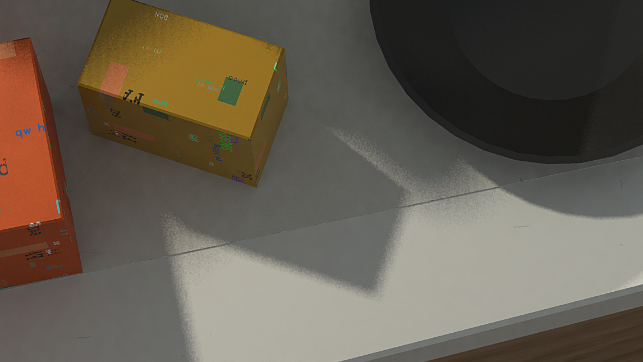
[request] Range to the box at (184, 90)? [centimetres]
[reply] It's 99.1cm away.
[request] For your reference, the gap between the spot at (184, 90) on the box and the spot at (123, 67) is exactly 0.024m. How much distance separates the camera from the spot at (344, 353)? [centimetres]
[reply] That's 102.6cm.
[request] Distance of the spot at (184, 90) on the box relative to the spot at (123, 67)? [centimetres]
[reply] It's 2.4cm, as stated.
